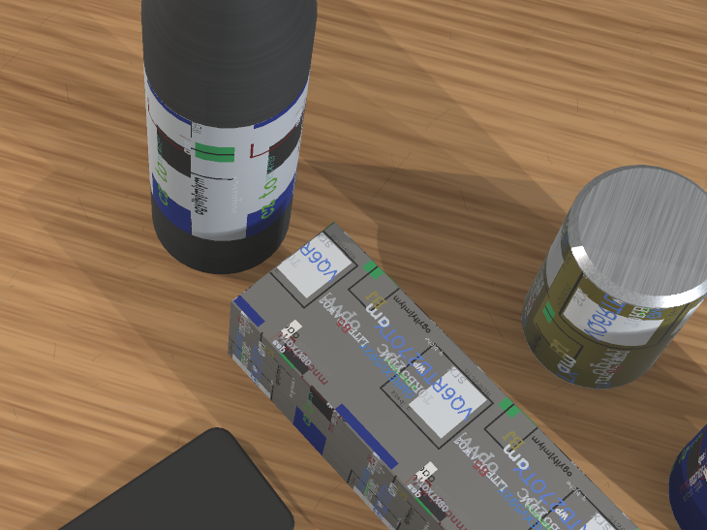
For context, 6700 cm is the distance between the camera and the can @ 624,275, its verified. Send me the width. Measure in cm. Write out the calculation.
6700 cm can't be right, so I'll go by the picture.
Distance from the camera ~ 67.5 cm
Opposite edges: (553, 241), (692, 313)
Apparent size = sqrt((692 - 553)**2 + (313 - 241)**2) = 157 px
Focal length ~ 1450 px
Physical size = distance from the camera * apparent size / focal length = 67.5 * 157 / 1450 = 7.3 cm
